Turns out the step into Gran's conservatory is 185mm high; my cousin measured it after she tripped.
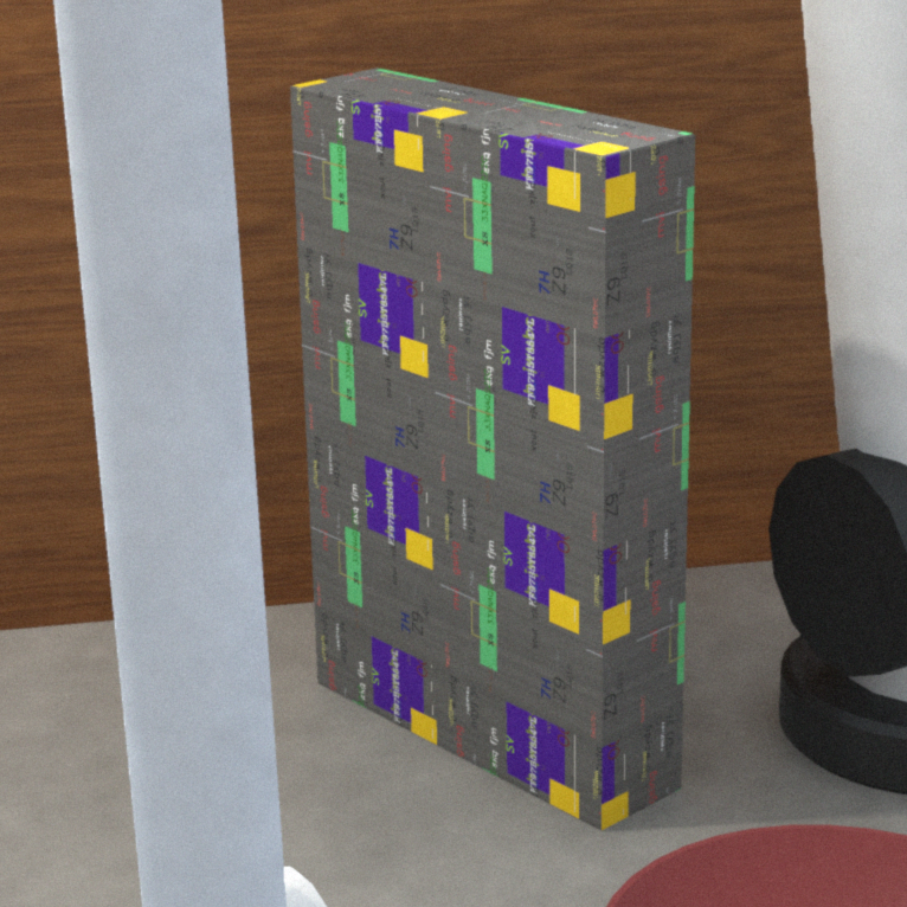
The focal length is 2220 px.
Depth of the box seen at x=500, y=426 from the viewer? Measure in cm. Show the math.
Real size ≈ 31.6 cm
Edges: (479, 766), (493, 92)
Size in pixels = √((493 − 479)² + (766 − 92)²) = 674 px
Depth = focal length × real size / size in pixels = 2220 × 31.6 / 674 = 104.1 cm
